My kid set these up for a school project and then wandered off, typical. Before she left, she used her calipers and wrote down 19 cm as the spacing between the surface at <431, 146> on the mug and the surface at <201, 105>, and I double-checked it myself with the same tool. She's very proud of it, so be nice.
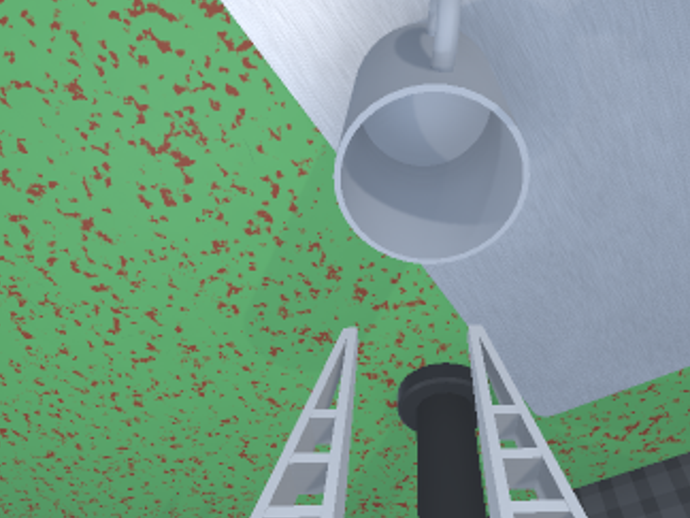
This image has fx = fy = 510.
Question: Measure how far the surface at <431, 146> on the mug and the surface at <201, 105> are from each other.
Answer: 19 cm

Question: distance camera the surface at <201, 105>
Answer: 44.5 cm

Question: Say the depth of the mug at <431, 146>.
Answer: 43.4 cm

